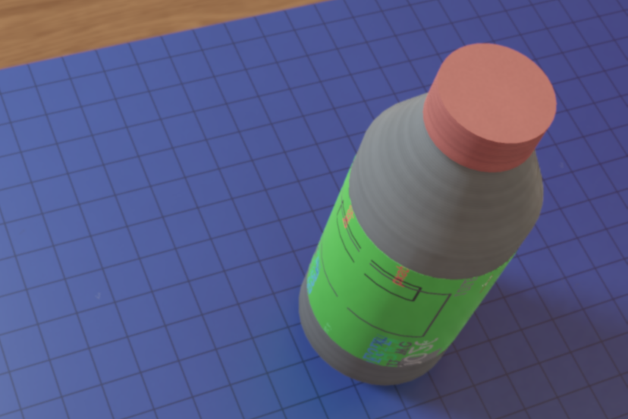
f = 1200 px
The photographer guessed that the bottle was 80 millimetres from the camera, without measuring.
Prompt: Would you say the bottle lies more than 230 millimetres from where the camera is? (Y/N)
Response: Y.

